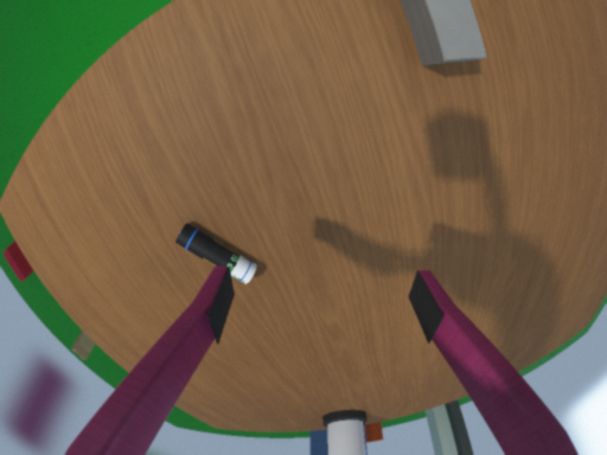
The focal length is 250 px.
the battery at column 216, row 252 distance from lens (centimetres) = 17.7
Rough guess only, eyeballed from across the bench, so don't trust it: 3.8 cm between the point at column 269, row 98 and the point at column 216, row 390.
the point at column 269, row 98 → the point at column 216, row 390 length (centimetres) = 43.7
